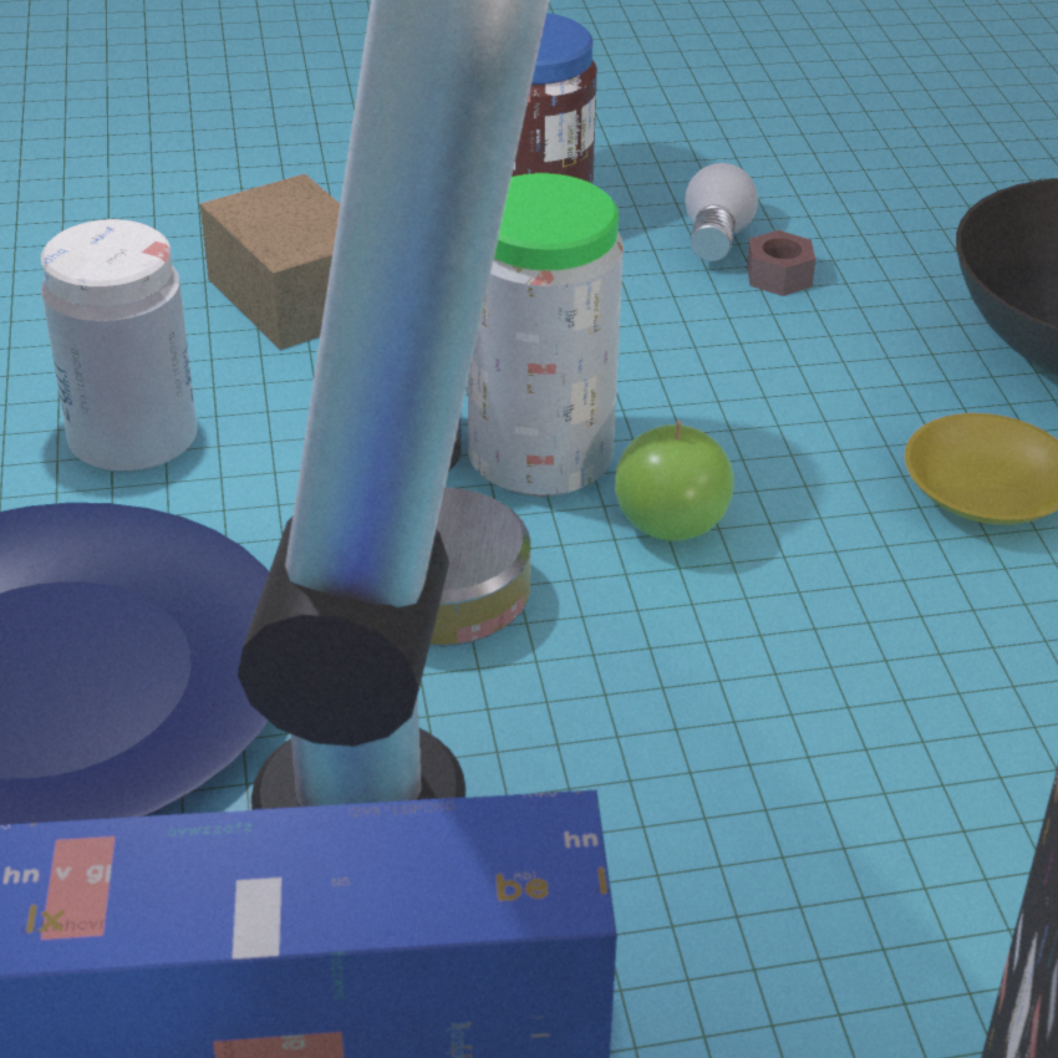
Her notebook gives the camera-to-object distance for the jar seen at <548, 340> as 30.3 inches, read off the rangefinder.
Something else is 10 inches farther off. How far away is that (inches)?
40.3
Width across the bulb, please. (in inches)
1.4
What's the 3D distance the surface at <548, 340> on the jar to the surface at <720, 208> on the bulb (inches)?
9.1
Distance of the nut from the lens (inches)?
37.6
